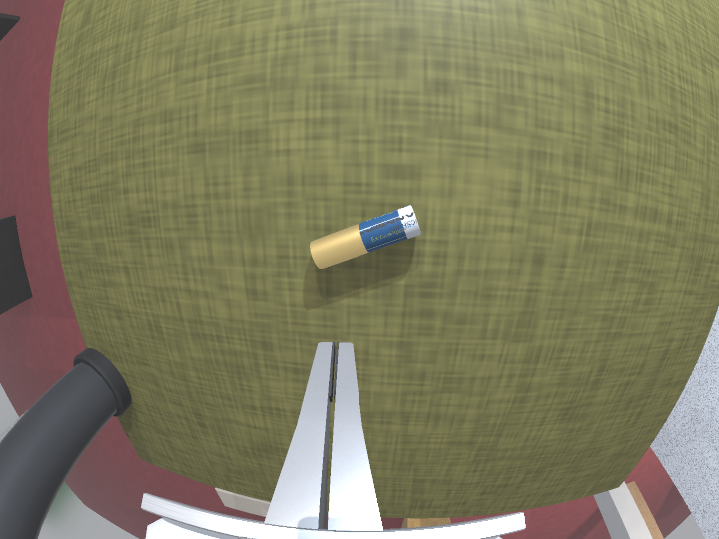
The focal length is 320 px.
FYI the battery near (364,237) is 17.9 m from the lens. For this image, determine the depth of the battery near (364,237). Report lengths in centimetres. I think there's been a mix-up: it looks like 17.9 cm, not 17.9 m.
